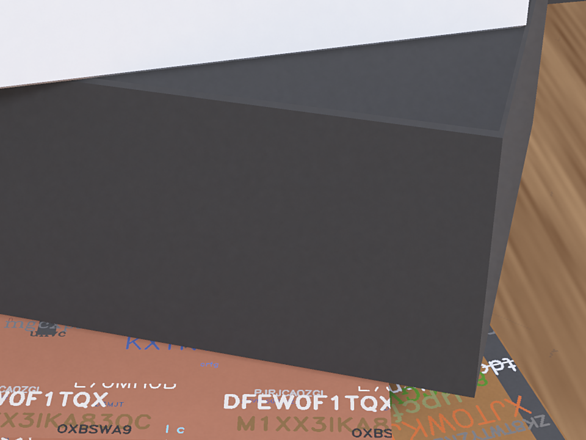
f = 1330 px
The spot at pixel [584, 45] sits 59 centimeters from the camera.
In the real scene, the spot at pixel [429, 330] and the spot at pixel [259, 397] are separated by 4.9 centimeters, point to point.
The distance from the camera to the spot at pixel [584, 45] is 59 centimeters.
